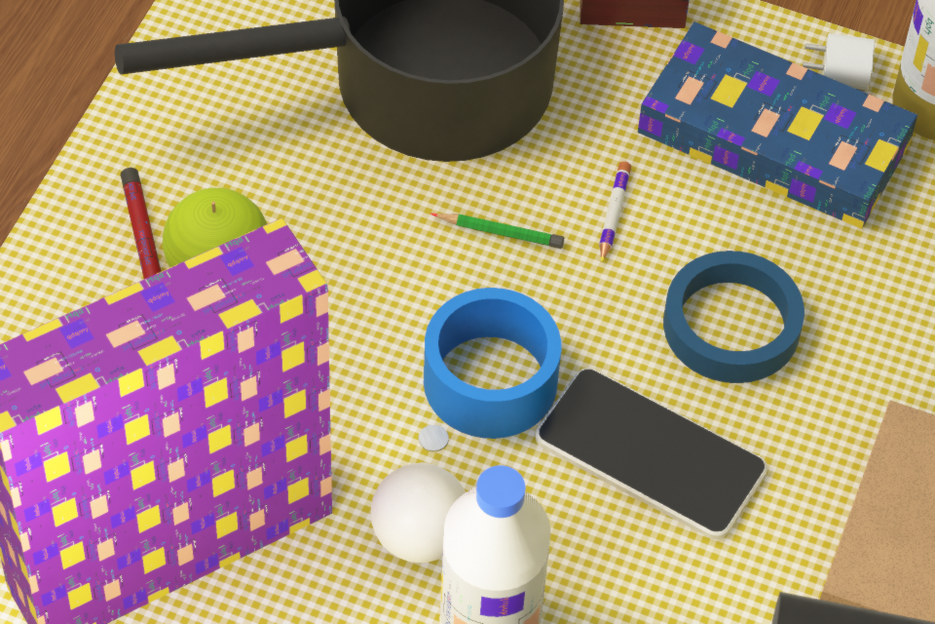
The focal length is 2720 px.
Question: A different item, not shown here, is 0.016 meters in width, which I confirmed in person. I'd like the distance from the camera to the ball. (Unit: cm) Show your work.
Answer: True size ≈ 5.1 cm
Edge pixels: (374, 496), (444, 521)
Apparent size = √((444 − 374)² + (521 − 496)²) = 74 px
Depth = focal length × true size ÷ apparent size = 2720 × 5.1 ÷ 74 = 187.5 cm
